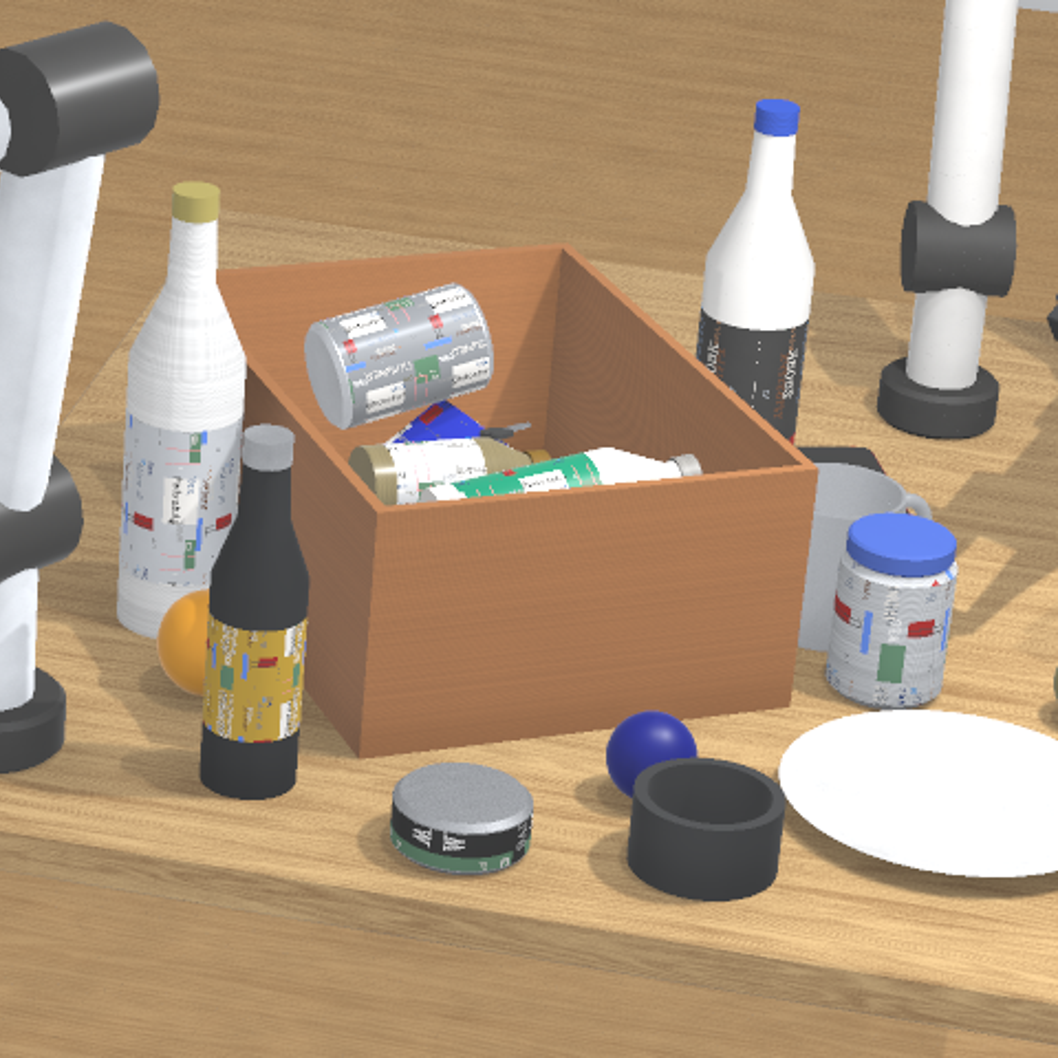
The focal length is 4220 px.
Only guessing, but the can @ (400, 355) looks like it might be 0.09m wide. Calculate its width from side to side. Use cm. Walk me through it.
Depth ≈ 281.1 cm
Edges: (383, 302), (414, 406)
Span in pixels = √((414 − 383)² + (406 − 302)²) = 109 px
Real span = depth × span in pixels / focal length = 281.1 × 109 / 4220 = 7.3 cm
